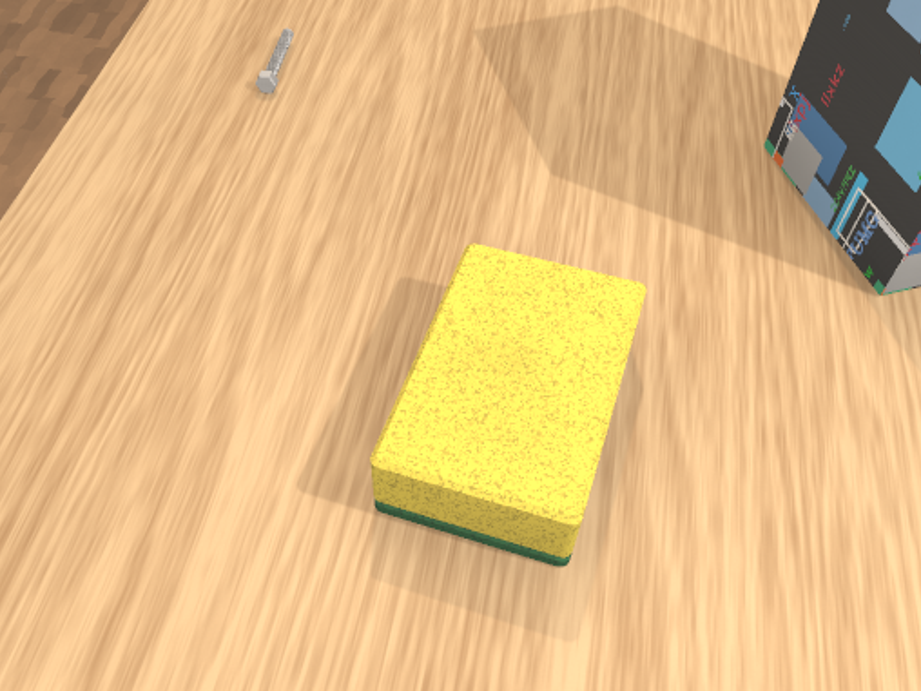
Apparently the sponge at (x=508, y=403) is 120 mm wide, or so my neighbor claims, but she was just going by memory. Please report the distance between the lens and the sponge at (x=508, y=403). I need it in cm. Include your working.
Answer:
True span ≈ 6.6 cm
Edges: (411, 367), (605, 427)
Span in the image = √((605 - 411)² + (427 - 367)²) = 203 px
Focal length ≈ 870 px
Distance = focal length · true span / span in the image = 870 · 6.6 / 203 = 28.3 cm
